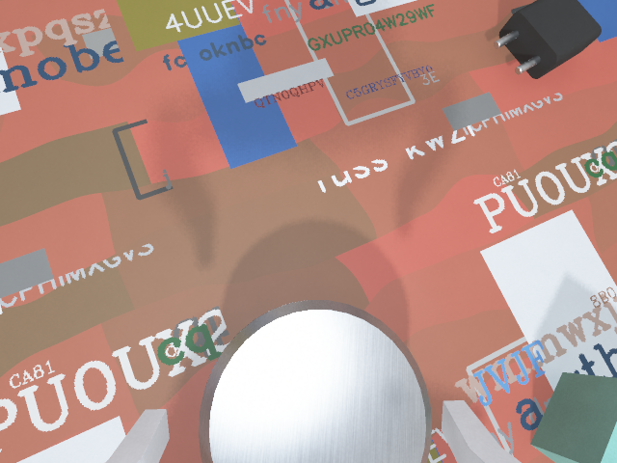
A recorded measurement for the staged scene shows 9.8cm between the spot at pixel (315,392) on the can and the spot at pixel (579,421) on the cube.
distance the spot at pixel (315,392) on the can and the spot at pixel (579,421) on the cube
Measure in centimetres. 9.8 centimetres
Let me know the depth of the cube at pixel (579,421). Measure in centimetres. 14.3 centimetres
